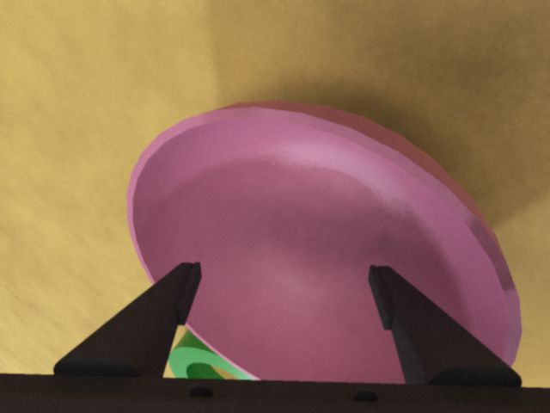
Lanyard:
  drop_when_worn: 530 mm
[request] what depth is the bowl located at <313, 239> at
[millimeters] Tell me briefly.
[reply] The distance from the camera to the bowl located at <313, 239> is 181 mm.
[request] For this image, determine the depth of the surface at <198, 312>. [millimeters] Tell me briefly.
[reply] Relative to the camera, the surface at <198, 312> sits at a depth of 184 mm.
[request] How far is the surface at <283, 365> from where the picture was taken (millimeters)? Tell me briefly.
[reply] The surface at <283, 365> has a depth from the camera of 185 mm.
